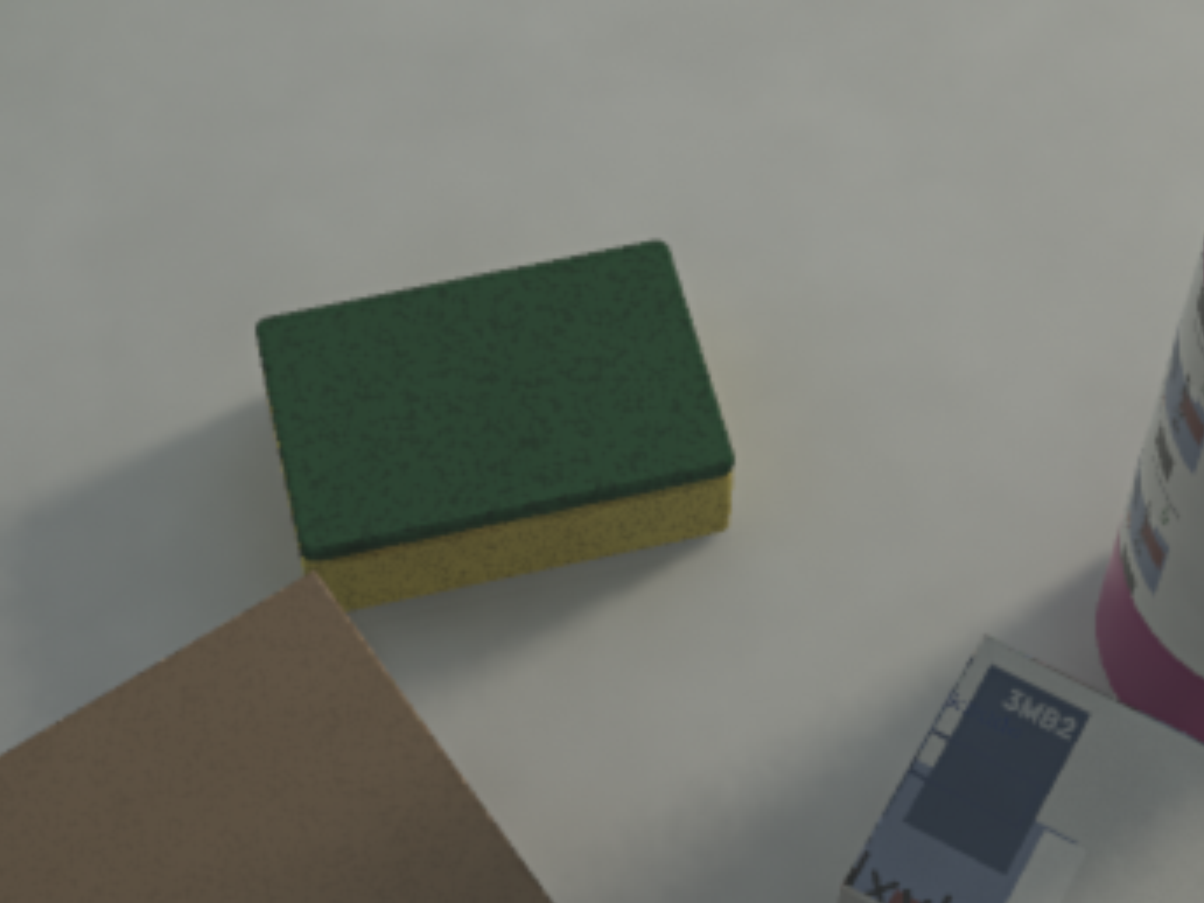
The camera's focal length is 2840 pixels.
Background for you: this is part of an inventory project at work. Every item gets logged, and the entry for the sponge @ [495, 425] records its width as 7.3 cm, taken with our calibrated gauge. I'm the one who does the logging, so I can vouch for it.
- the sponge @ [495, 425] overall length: 10.3 cm
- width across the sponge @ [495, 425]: 7.3 cm
